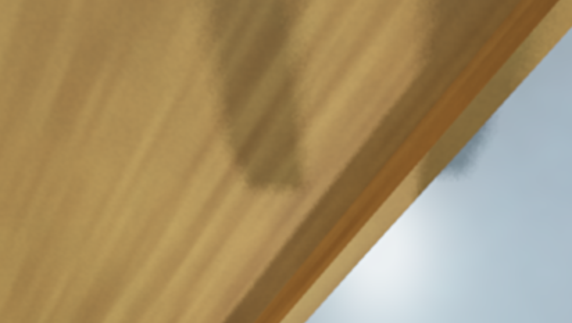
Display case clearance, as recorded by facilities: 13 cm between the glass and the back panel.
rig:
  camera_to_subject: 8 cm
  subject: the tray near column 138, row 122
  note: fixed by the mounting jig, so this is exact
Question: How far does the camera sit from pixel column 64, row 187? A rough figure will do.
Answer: About 9 cm.

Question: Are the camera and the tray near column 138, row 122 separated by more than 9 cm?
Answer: No.

